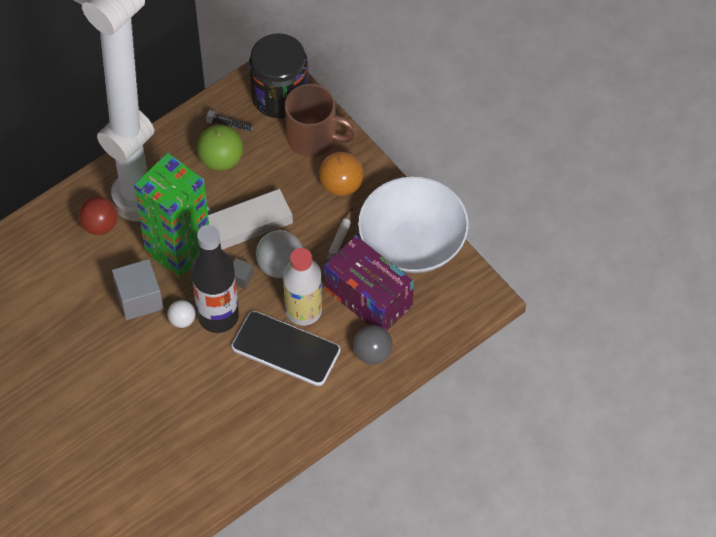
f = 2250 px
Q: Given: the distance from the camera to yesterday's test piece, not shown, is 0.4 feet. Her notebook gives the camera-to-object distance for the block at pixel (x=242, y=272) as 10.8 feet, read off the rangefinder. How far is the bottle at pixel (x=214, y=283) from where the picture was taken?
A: Along the camera's viewing axis, the bottle at pixel (x=214, y=283) is 10.3 feet out.
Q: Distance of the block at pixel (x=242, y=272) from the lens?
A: In camera coordinates, the block at pixel (x=242, y=272) has a depth of 10.8 feet.
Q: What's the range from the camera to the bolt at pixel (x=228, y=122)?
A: The distance between the lens and the bolt at pixel (x=228, y=122) is 11.3 feet.
